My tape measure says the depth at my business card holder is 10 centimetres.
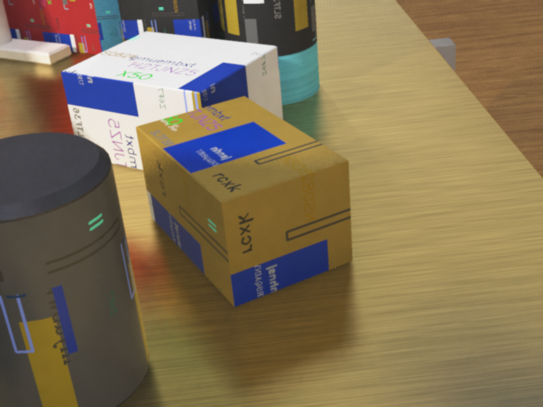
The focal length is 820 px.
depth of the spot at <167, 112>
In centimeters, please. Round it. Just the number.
53
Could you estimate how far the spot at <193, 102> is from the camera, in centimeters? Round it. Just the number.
51
